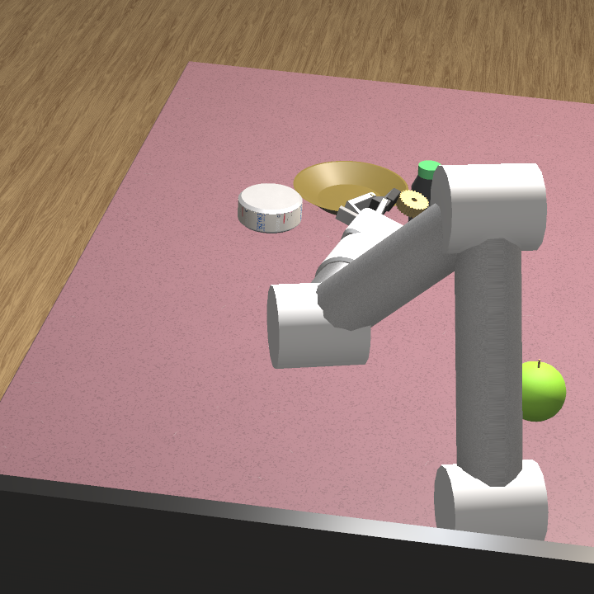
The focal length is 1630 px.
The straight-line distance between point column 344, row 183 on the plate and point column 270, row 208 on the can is 18 cm.
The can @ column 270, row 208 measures 8 cm across.
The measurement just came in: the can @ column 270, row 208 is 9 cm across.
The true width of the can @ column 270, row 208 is 9 cm.
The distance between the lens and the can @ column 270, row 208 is 230 cm.
